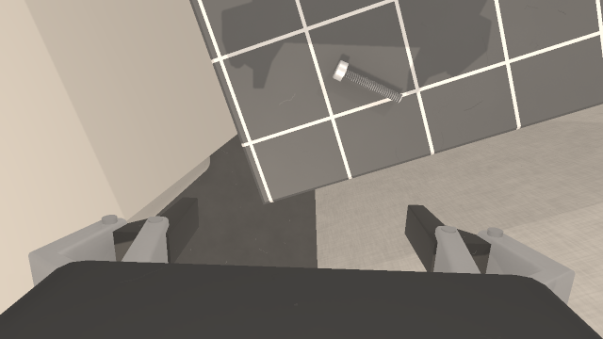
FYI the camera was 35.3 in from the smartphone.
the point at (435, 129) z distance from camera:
9.3 in
